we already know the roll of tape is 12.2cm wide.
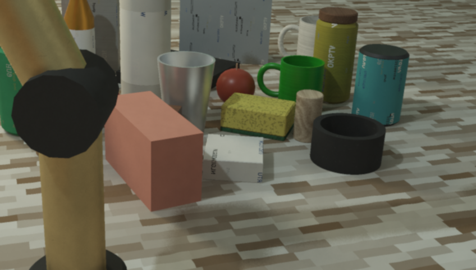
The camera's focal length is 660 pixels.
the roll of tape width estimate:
12.2cm
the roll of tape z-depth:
111cm
